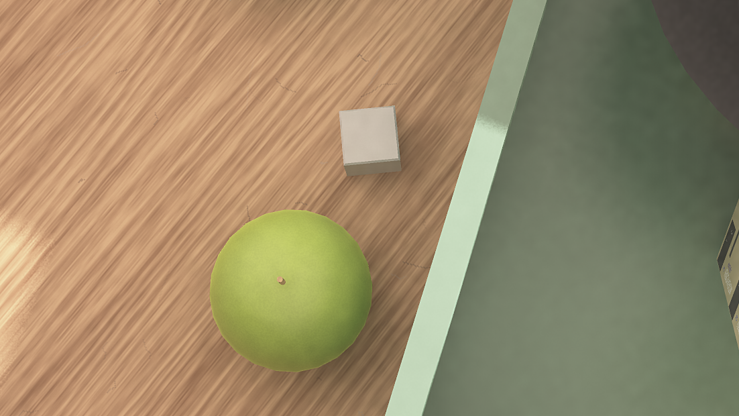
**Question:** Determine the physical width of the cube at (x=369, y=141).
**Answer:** roughly 27 mm

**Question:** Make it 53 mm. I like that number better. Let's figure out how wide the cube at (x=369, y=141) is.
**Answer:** roughly 27 mm

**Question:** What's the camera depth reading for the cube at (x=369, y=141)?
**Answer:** roughly 563 mm

